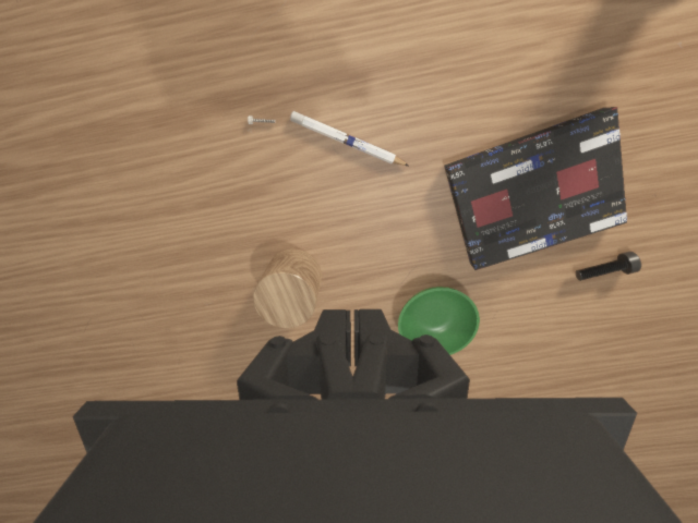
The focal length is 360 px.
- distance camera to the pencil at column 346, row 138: 33 centimetres
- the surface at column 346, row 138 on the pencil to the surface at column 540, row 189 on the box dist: 19 centimetres
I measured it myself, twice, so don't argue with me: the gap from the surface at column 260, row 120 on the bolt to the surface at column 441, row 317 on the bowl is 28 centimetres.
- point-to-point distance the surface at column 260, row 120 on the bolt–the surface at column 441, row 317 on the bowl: 28 centimetres
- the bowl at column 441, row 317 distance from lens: 41 centimetres
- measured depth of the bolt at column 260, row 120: 33 centimetres
